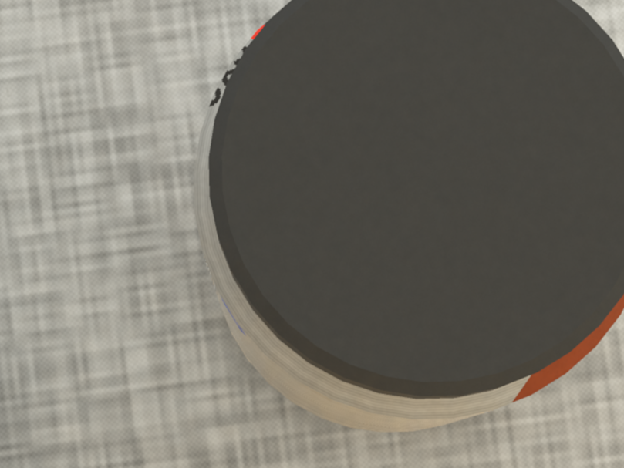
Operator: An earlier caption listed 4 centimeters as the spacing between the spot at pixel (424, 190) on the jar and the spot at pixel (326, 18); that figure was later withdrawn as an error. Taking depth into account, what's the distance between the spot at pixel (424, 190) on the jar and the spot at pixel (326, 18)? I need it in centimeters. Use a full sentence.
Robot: Measured in 3D, the distance from the spot at pixel (424, 190) on the jar to the spot at pixel (326, 18) is 3 centimeters.
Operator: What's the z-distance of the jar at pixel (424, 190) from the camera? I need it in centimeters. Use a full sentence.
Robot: Measured from the camera, the jar at pixel (424, 190) is 32 centimeters away.
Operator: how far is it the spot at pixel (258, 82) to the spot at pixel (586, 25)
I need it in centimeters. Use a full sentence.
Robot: Between the spot at pixel (258, 82) and the spot at pixel (586, 25), the distance is 5 centimeters.
